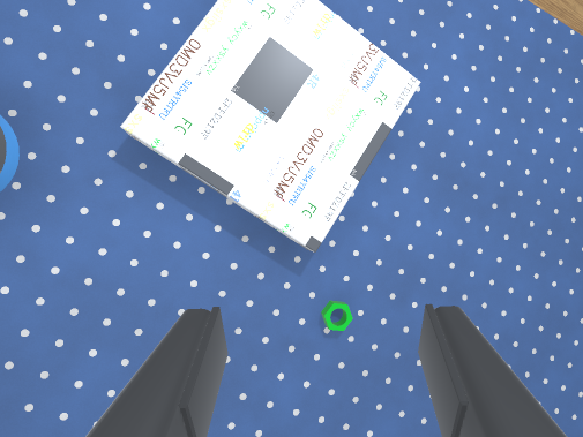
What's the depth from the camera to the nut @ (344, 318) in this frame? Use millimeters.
Approx. 285 mm.
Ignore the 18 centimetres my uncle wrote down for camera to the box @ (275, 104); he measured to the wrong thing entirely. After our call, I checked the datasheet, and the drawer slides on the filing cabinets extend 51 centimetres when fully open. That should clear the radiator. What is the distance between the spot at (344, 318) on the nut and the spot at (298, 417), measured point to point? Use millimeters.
Approx. 79 mm.
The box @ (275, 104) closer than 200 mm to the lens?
No.
